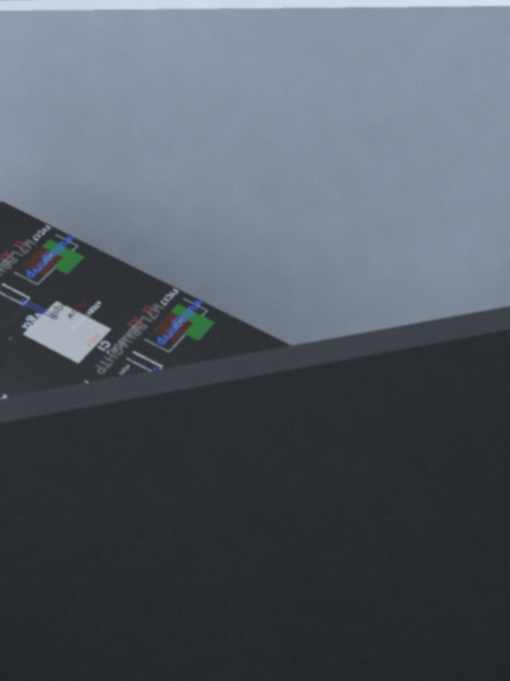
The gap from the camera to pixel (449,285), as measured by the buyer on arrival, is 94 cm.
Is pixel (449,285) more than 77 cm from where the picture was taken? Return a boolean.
True
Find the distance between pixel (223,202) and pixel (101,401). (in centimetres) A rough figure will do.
46 cm.
